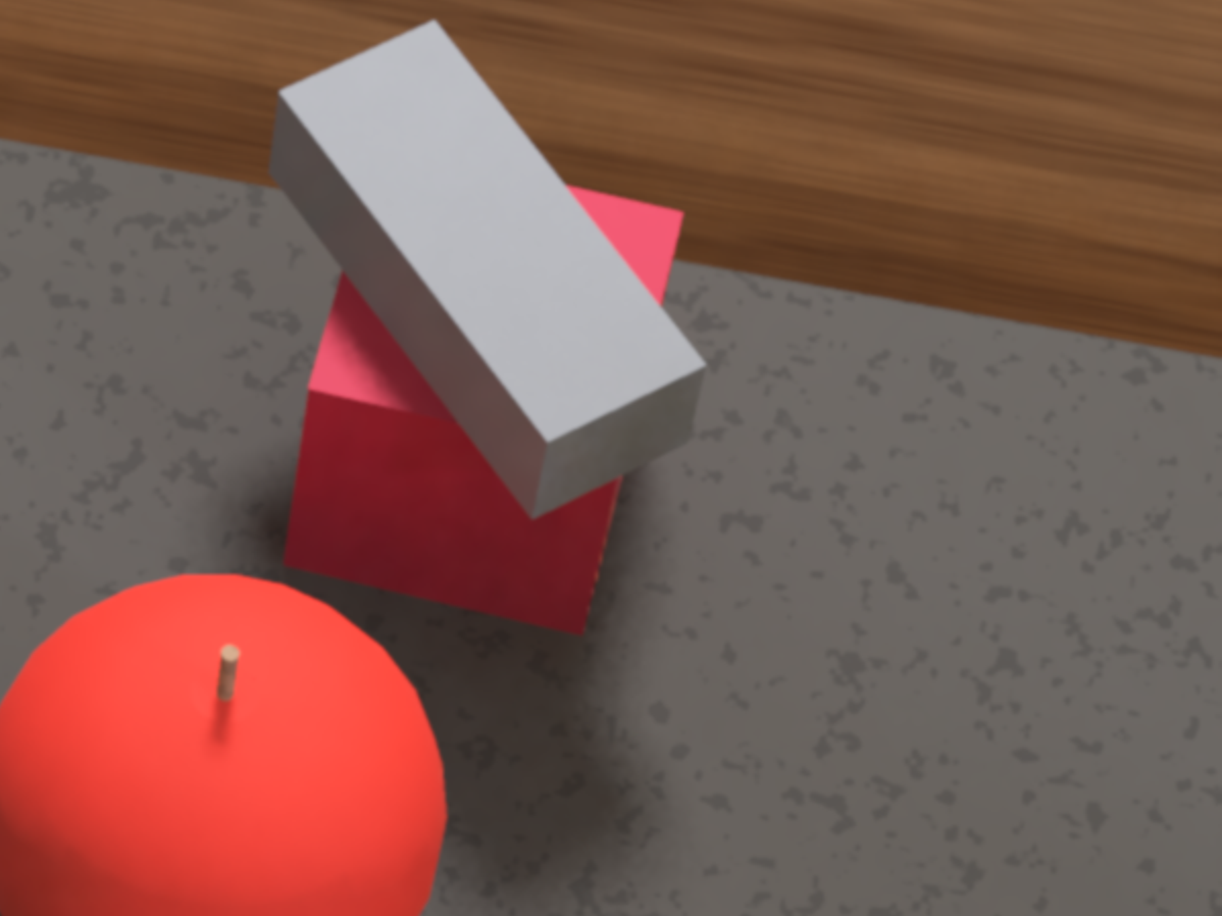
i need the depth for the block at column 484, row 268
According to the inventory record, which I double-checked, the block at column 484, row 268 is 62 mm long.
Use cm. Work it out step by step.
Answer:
Real span ≈ 6.2 cm (given)
Edges: (334, 67), (636, 465)
Span in pixels = sqrt((636 - 334)^2 + (465 - 67)^2) = 500 px
Focal length ≈ 6070 px
Distance = focal length * real span / span in pixels = 6070 * 6.2 / 500 = 75.3 cm
